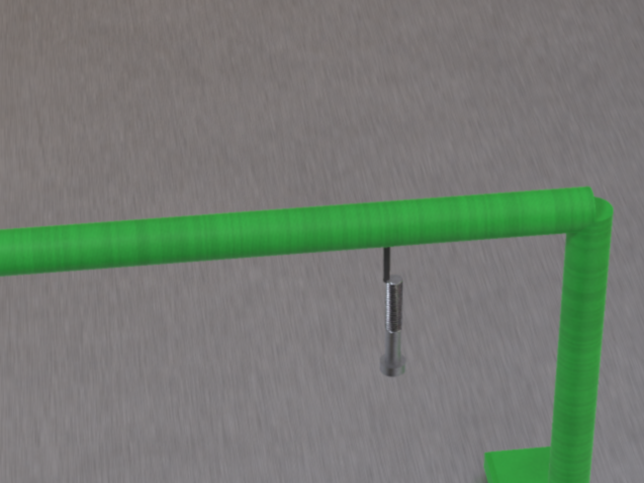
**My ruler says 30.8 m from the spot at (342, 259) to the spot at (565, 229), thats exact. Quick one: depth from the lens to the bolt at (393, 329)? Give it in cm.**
Roughly 79 cm

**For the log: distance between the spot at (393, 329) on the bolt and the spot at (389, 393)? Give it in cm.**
Roughly 20 cm

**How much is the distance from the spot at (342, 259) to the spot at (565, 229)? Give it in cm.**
That 30.8 m doesn't fit this picture. I'd estimate 30.8 cm.

